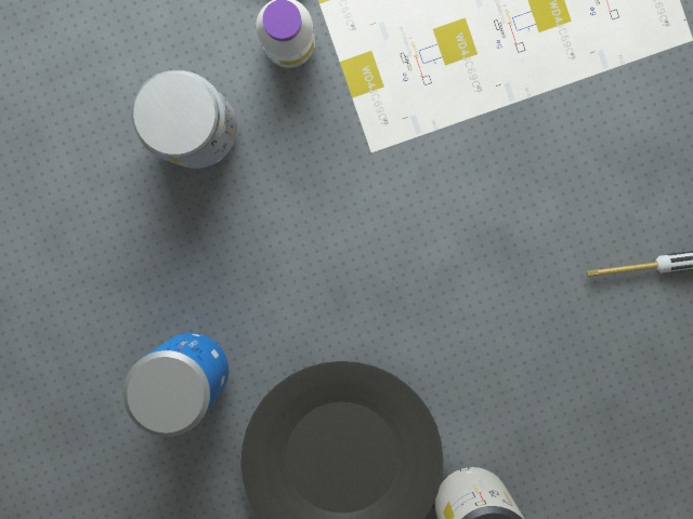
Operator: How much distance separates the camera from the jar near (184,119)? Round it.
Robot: It's about 71 cm away.
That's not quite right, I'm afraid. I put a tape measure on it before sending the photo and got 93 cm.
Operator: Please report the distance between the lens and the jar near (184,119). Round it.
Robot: 93 cm, going by the figure you gave.
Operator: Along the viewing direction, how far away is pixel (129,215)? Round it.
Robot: The depth is 108 cm.
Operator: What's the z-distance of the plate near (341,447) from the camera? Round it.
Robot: It's 108 cm away.
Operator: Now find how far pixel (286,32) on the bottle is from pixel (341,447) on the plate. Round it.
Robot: It comes to 47 cm.
